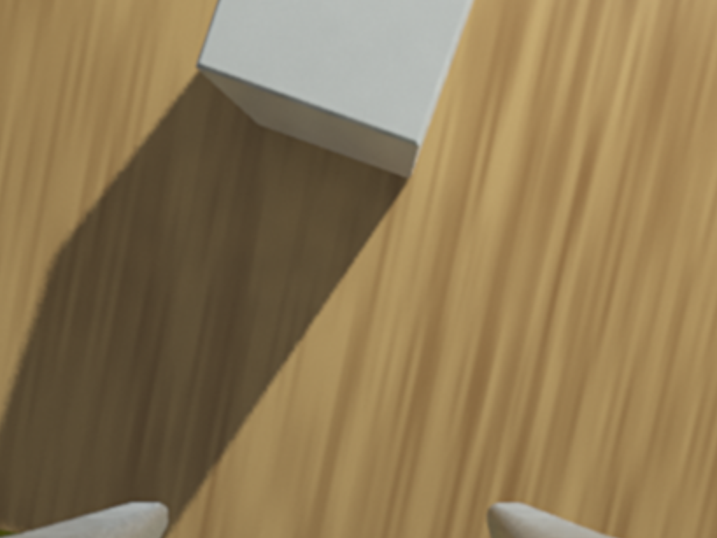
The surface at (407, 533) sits 193 mm from the camera.
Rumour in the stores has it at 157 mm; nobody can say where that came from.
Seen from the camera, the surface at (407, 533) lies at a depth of 193 mm.
